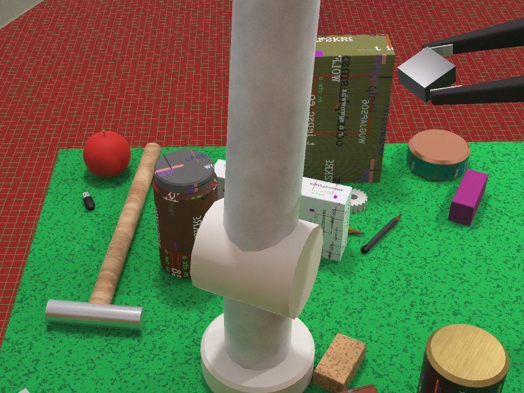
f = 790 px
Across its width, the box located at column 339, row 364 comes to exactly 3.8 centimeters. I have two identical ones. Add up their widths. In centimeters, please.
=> 7.6
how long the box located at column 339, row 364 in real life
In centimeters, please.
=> 6.4
